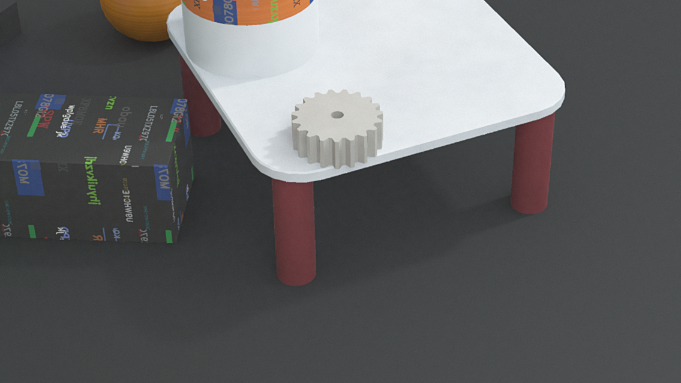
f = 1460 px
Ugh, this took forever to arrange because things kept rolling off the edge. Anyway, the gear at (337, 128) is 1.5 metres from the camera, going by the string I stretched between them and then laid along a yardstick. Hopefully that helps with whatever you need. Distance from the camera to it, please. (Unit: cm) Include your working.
Distance = 150.0 cm (given)
No estimate is needed, so the answer is 150.0 cm.
